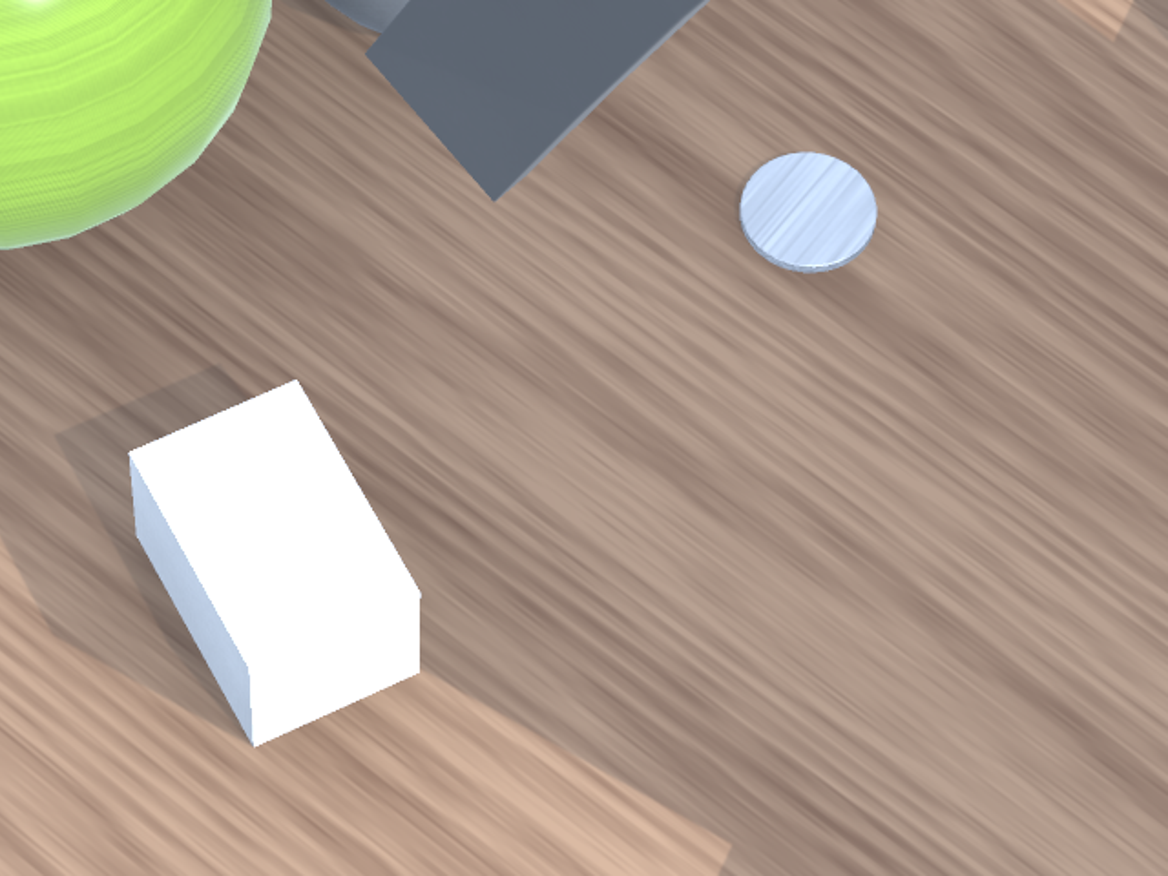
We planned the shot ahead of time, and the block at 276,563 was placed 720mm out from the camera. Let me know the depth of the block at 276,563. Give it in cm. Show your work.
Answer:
Depth ≈ 72.0 cm, as given
No estimate is needed, so the answer is 72.0 cm.
